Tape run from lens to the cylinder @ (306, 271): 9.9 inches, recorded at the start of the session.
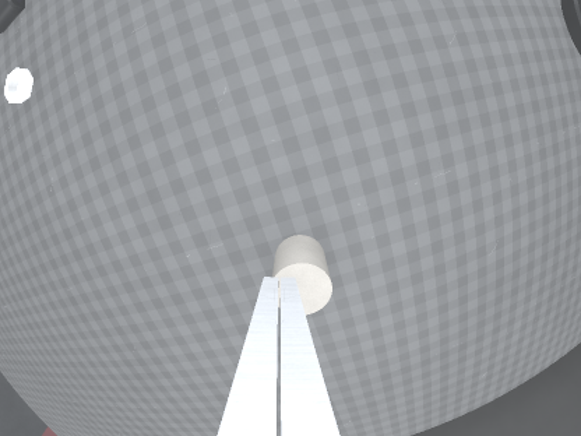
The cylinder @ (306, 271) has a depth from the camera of 9.9 inches.
